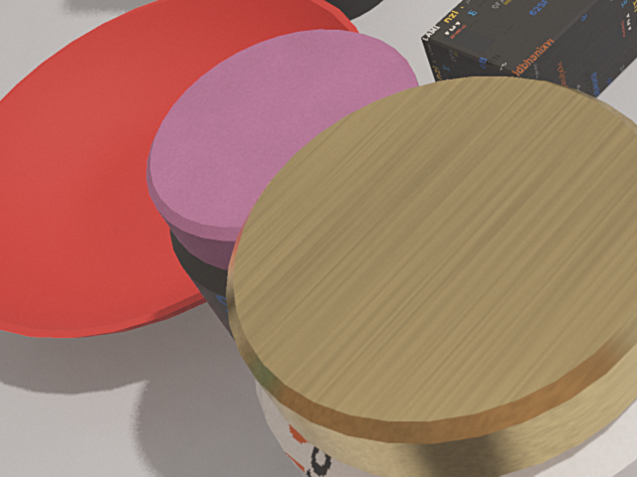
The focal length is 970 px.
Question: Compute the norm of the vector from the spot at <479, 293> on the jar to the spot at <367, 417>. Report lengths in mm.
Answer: 22

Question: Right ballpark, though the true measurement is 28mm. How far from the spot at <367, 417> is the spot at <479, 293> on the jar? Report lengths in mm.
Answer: 28

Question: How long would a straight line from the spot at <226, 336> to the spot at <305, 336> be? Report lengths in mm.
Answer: 255

